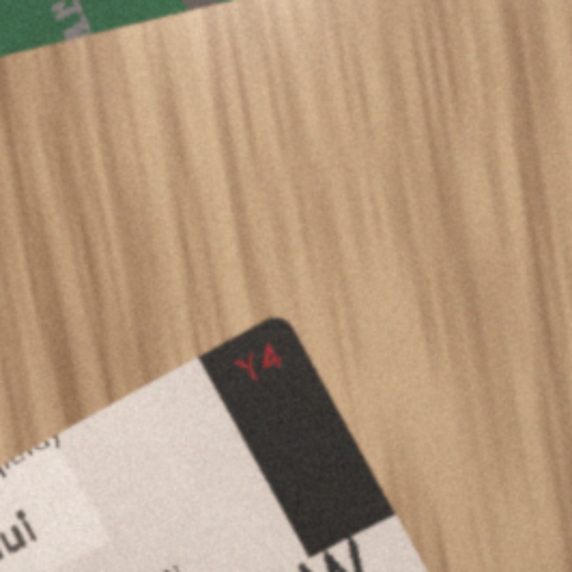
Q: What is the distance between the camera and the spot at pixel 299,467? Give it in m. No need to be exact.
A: 0.11
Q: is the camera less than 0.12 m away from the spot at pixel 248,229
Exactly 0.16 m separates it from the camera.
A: no
